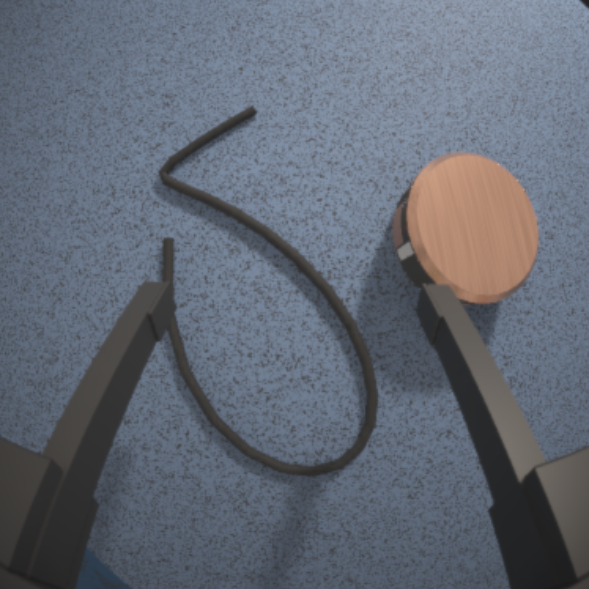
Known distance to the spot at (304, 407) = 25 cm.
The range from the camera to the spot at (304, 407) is 25 cm.
